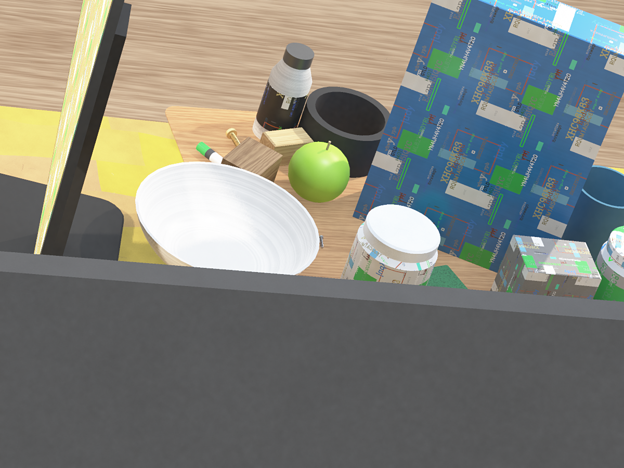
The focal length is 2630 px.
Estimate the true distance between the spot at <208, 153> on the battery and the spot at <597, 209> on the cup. 0.4 m.
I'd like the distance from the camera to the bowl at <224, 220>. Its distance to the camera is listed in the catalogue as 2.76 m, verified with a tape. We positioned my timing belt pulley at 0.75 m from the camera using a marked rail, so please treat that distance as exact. 2.76 m.
